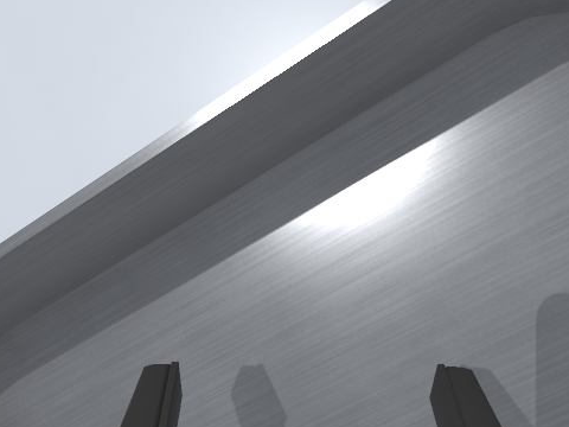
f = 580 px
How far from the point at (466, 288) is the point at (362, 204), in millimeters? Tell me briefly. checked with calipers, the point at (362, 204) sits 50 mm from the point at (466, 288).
Straight line: 50 mm.
